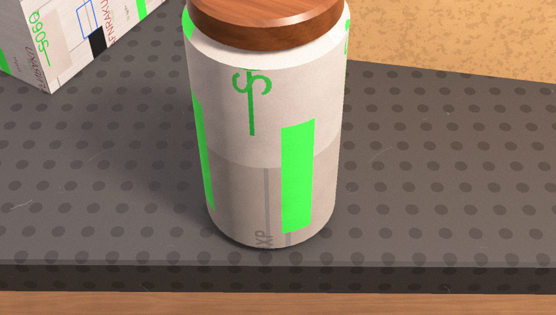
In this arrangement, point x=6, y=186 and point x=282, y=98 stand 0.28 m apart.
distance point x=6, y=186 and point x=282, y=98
0.28 m

